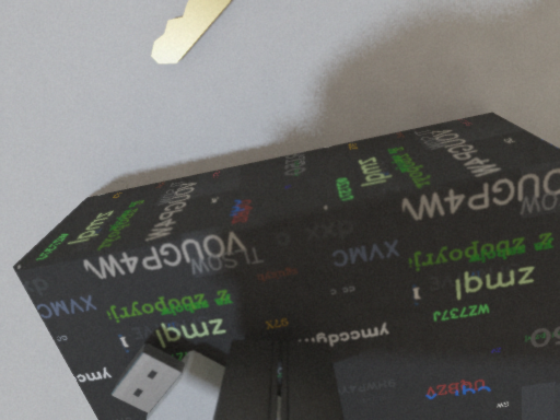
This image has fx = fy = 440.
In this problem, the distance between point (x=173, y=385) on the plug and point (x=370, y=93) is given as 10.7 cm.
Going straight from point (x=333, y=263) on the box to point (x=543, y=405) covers 8.2 cm.
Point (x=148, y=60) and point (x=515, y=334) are 13.7 cm apart.
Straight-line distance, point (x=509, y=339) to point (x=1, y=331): 19.8 cm.
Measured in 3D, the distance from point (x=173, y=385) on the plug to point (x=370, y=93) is 10.7 cm.
